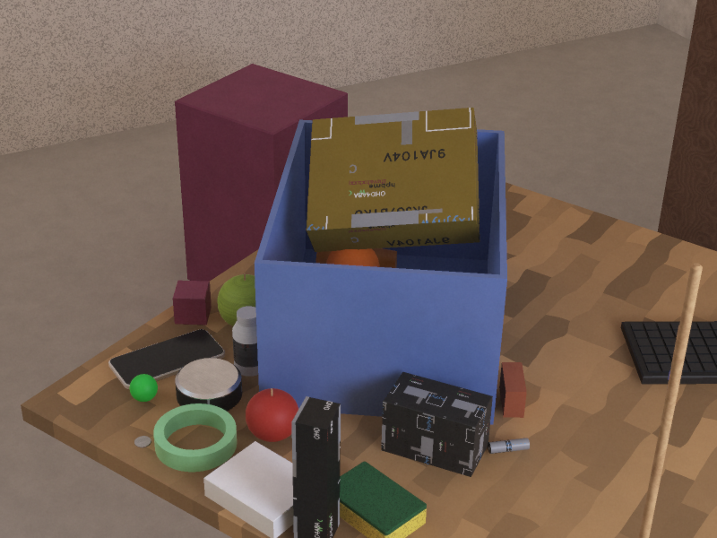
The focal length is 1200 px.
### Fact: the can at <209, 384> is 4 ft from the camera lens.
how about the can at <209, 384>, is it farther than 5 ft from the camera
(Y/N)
N

